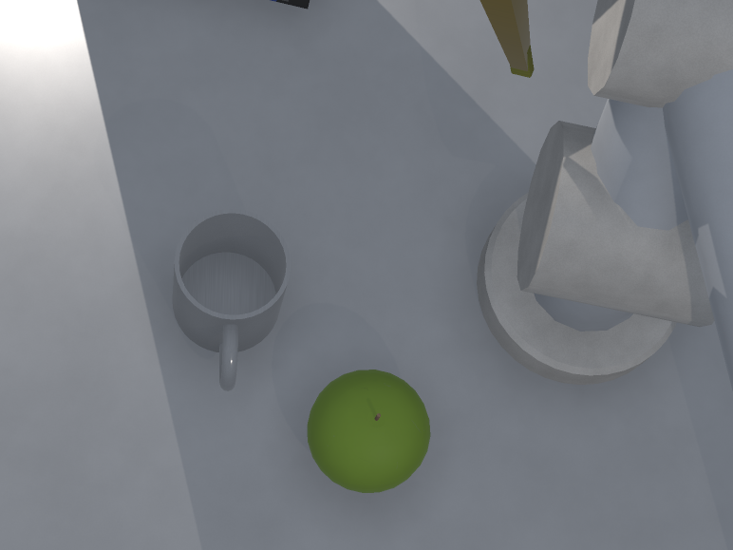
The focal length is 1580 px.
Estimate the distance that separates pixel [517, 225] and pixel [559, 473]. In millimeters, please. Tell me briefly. ~174 mm
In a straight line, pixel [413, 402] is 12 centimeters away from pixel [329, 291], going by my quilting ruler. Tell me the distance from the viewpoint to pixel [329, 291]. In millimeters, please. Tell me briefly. 1076 mm.
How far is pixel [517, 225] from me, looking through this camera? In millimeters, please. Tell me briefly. That's 1072 mm.
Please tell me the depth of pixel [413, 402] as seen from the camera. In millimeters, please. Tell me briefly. 995 mm from the camera.
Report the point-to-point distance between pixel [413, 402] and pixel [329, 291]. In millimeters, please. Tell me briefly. Based on your figure, 120 mm.
